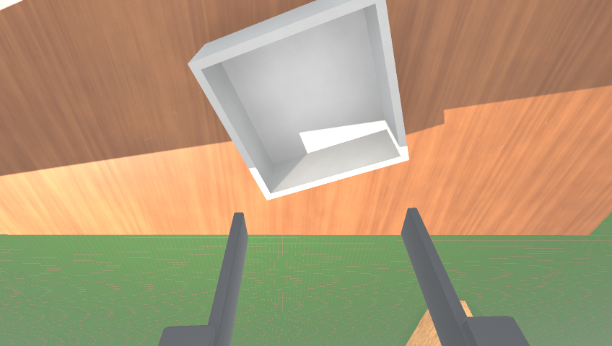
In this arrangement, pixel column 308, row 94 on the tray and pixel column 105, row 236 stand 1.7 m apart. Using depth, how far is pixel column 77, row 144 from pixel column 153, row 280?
around 1.813 m
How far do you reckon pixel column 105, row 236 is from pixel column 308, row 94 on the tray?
1.7 m
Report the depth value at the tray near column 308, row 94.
around 0.236 m
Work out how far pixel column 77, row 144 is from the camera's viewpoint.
around 0.258 m
